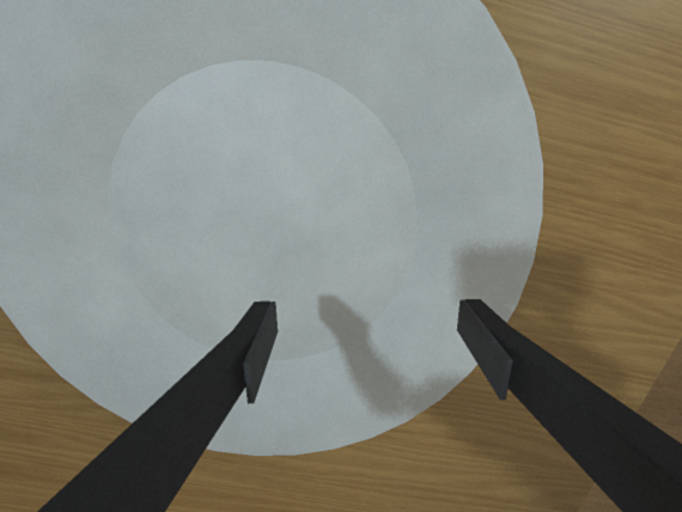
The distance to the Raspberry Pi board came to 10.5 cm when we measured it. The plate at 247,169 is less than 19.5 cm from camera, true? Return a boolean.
True

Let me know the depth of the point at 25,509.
Around 23.8 cm.

